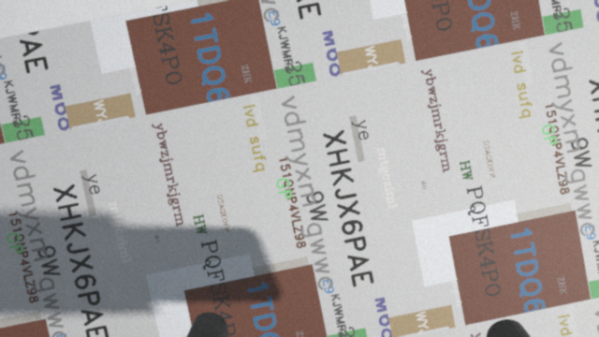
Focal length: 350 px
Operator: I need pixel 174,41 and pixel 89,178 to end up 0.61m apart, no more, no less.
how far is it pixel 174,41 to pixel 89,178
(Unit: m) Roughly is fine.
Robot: 0.06m
